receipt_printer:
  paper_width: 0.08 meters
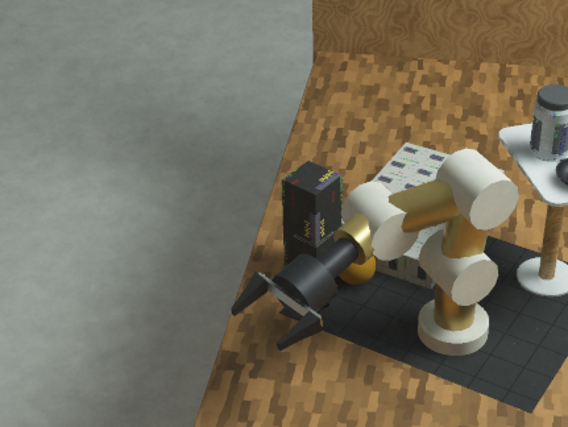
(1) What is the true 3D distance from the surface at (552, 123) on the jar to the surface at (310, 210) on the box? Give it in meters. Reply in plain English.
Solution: roughly 0.41 meters
